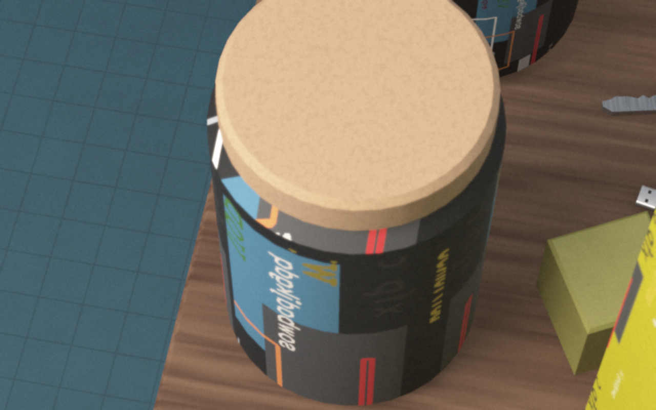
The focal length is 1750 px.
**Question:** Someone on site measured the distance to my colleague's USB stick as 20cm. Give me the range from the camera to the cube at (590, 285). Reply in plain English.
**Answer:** Estimated at 54.1cm.

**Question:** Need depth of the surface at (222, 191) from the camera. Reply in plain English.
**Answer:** Looks like 47.6cm.

